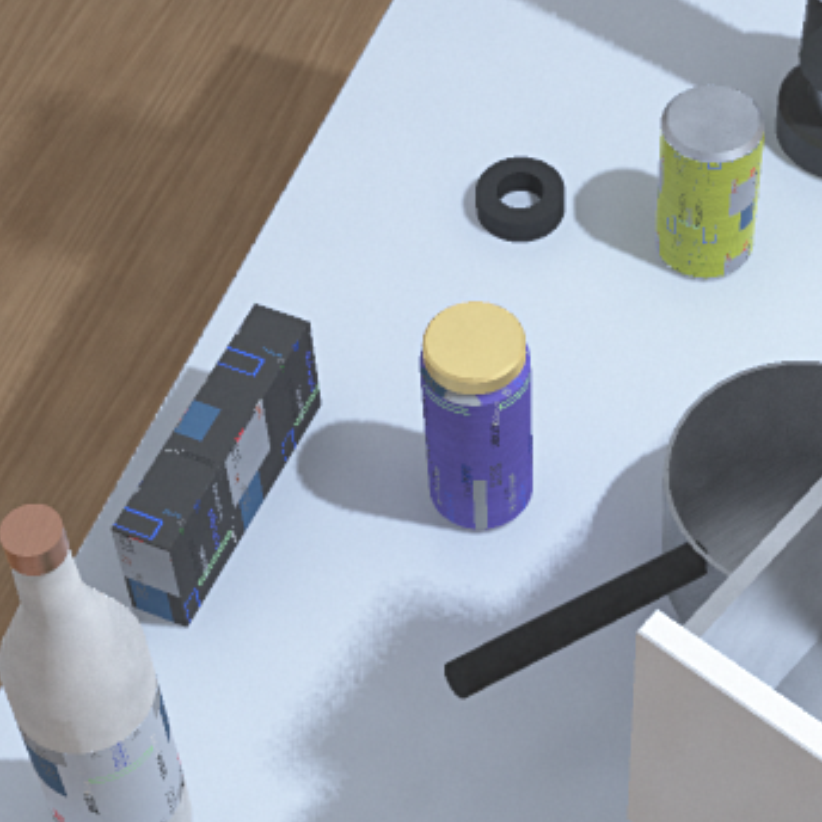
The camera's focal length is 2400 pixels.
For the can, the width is 0.06 m.
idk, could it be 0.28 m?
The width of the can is 0.06 m.
